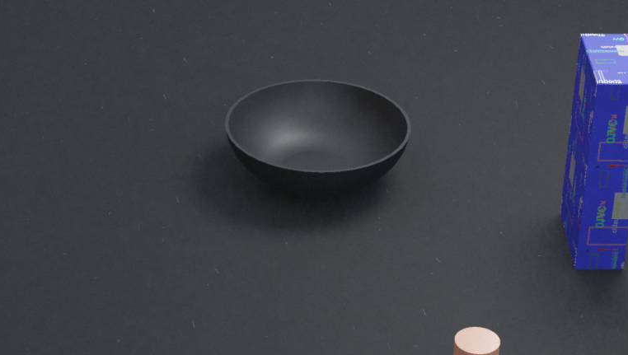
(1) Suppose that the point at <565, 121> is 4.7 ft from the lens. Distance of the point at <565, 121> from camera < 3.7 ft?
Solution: No
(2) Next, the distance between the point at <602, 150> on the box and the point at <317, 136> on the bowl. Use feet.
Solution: Roughly 0.8 ft
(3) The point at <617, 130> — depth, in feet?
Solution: Roughly 4 ft
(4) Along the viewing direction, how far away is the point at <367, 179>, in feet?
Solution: Roughly 4.3 ft
